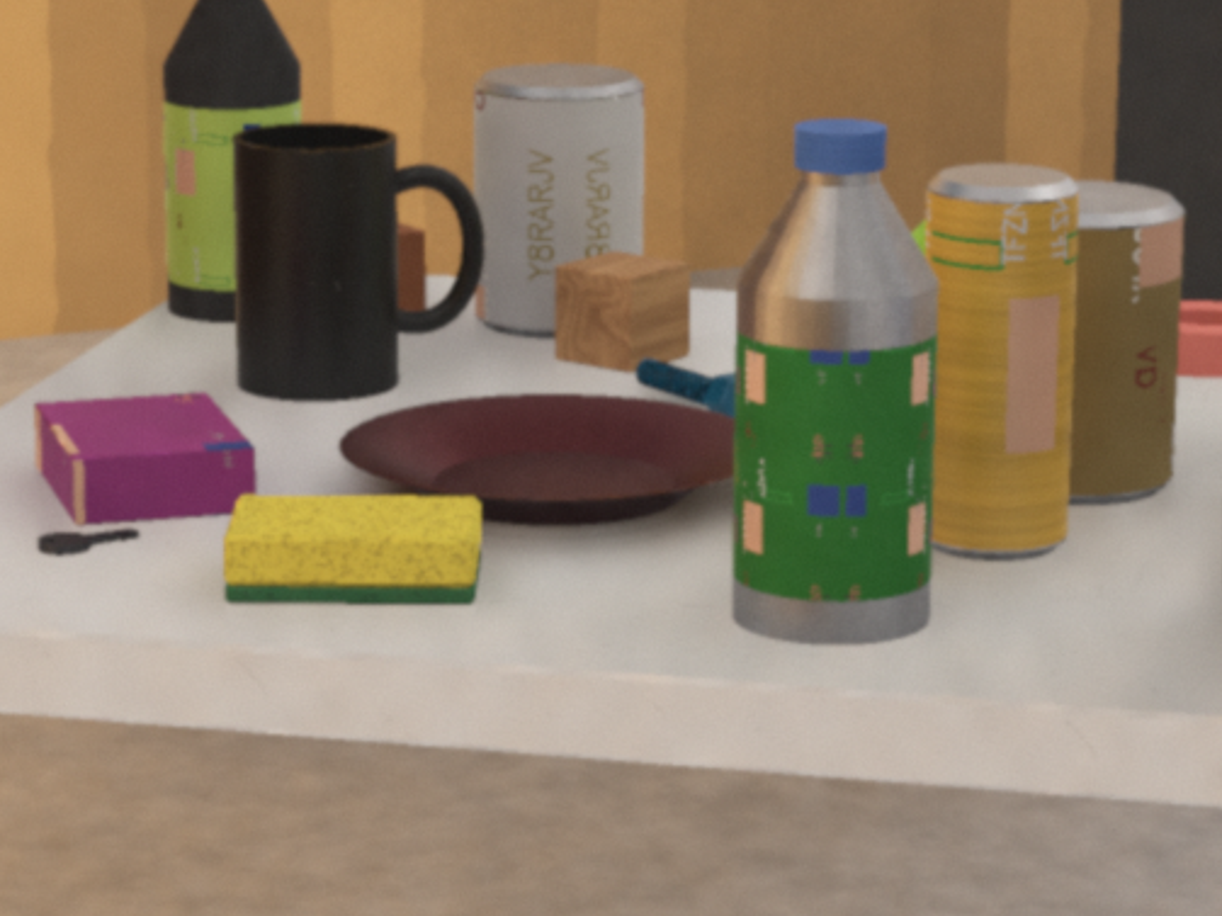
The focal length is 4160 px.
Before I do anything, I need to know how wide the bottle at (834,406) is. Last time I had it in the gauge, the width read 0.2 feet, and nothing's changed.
The width of the bottle at (834,406) is 0.2 feet.
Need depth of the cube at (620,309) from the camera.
Seen from the camera, the cube at (620,309) lies at a depth of 5.4 feet.
